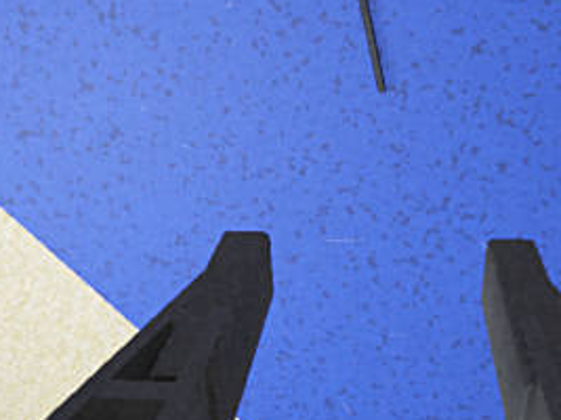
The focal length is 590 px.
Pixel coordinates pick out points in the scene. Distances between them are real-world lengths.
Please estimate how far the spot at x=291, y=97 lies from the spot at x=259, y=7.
2.1 inches.
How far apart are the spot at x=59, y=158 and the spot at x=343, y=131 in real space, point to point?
7.2 inches.
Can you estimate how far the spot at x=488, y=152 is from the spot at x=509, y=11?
3.3 inches.
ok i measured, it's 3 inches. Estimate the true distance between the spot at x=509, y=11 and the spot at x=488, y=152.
3 inches.
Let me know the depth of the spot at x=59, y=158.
14.3 inches.
